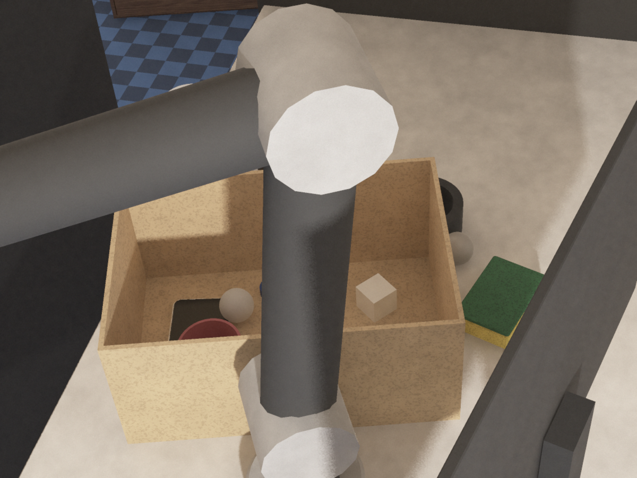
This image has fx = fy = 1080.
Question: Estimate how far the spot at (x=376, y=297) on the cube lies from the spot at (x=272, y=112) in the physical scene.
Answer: About 596mm

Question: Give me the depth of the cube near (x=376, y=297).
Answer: About 1320mm

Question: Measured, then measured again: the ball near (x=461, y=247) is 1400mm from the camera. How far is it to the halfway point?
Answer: 700mm

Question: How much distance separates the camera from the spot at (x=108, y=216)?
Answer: About 2214mm

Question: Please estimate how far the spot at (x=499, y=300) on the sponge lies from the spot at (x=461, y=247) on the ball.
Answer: About 96mm

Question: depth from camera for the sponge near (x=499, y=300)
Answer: About 1342mm

